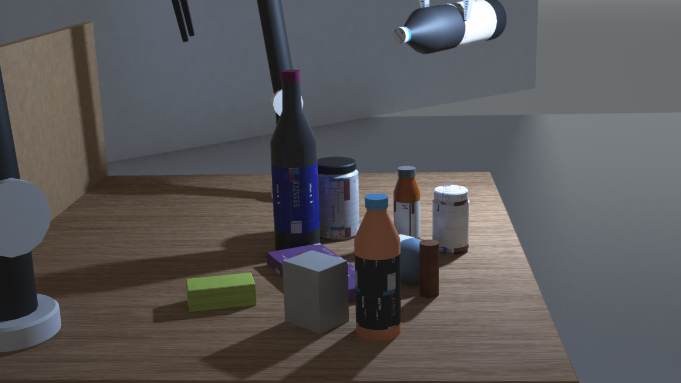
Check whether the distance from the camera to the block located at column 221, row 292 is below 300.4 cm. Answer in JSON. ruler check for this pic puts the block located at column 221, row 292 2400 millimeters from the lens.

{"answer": true}

